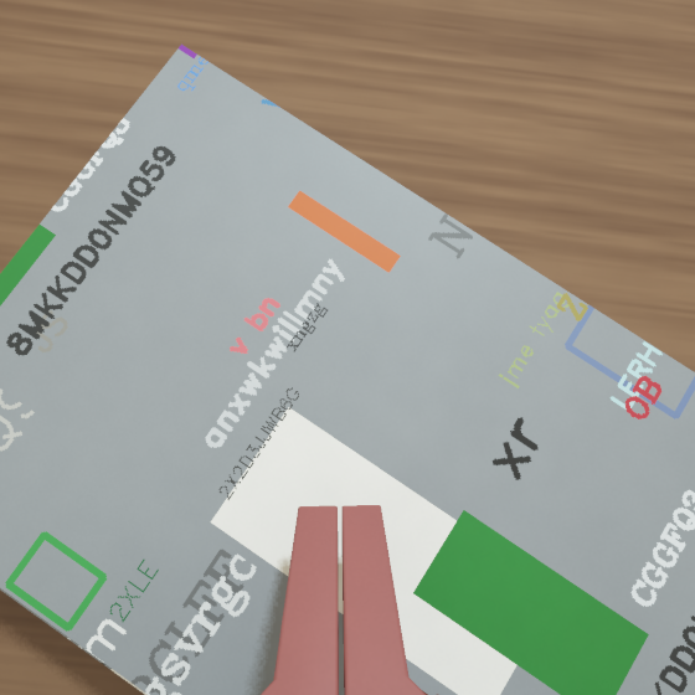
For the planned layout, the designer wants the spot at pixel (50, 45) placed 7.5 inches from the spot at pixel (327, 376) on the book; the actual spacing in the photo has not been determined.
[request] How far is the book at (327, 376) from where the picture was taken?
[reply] About 5.4 inches.
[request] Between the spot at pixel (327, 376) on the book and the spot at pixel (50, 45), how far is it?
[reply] About 6 inches.
